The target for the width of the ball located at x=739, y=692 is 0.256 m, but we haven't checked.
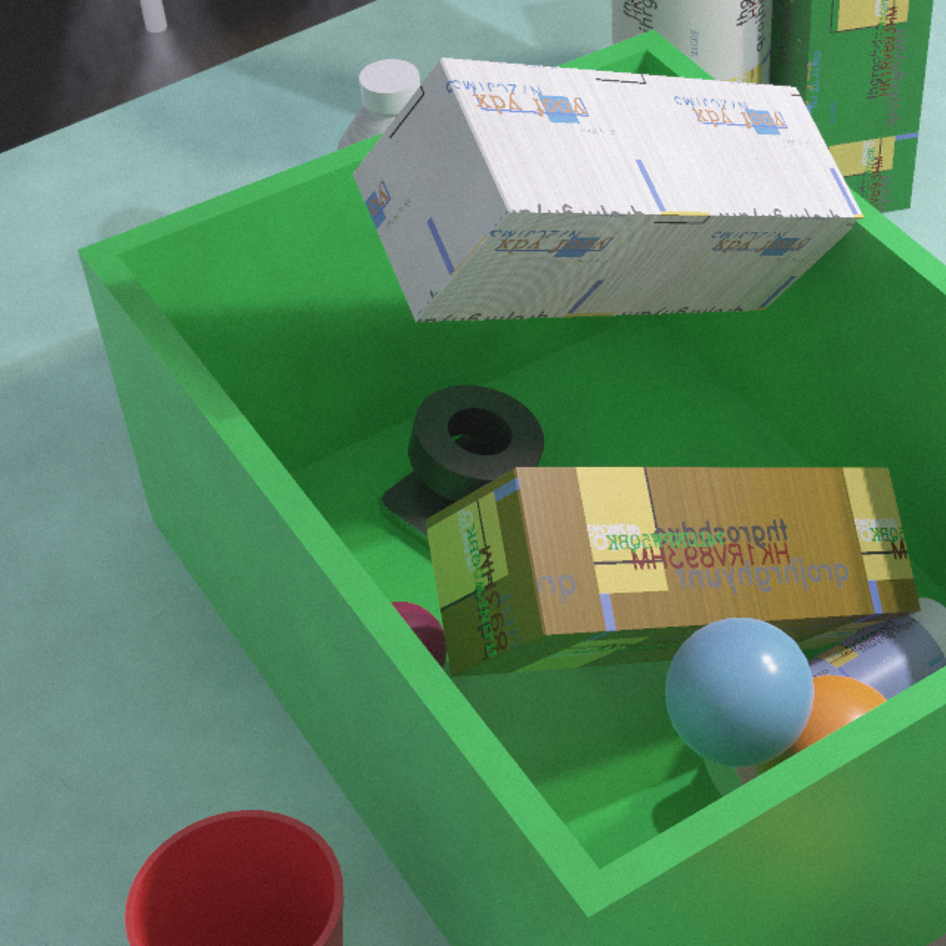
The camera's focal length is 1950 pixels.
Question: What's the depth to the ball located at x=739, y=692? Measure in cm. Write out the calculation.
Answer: True size ~ 5.5 cm
Opposite edges: (665, 692), (813, 692)
Apparent size = 813 - 665 = 148 px
Depth = focal length * true size / apparent size = 1950 * 5.5 / 148 = 72.5 cm
